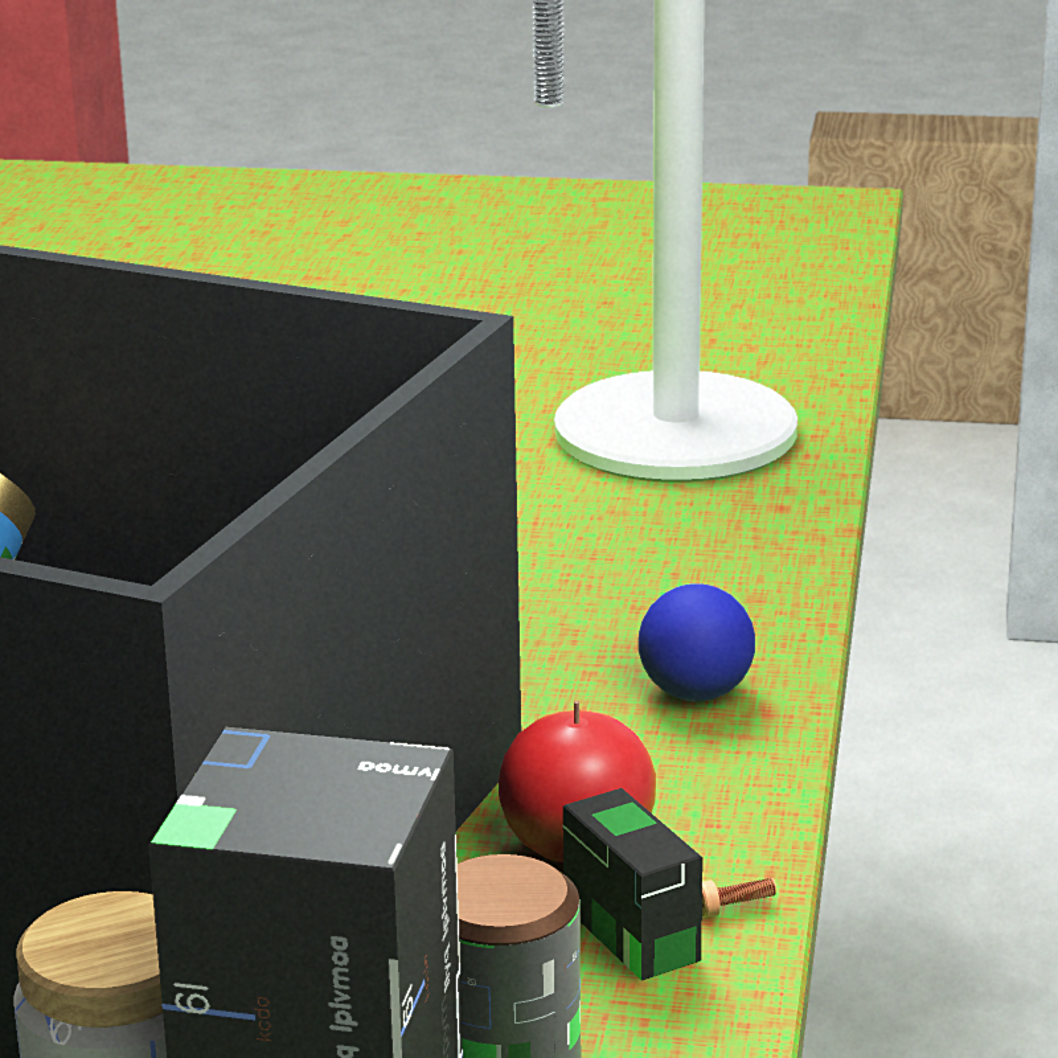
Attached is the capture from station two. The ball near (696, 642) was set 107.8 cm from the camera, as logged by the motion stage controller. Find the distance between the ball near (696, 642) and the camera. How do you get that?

Distance from the camera = 107.8 cm (as stated)
Answer: 107.8 cm
